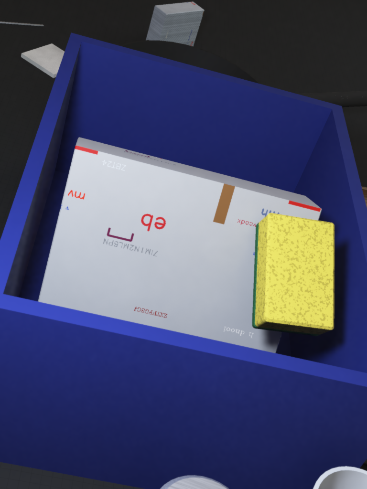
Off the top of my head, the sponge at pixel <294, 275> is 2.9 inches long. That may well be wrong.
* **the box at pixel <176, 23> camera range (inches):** 45.9
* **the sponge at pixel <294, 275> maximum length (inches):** 3.7
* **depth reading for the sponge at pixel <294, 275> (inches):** 23.7
